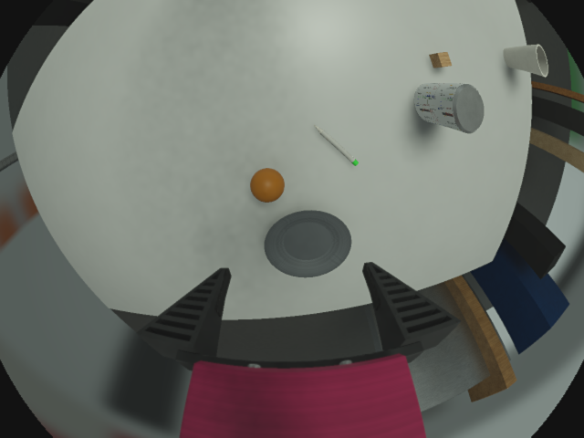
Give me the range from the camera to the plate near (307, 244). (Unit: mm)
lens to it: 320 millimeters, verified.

320 millimeters

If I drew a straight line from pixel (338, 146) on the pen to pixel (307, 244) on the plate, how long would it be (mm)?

159 millimeters

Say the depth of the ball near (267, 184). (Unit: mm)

225 millimeters

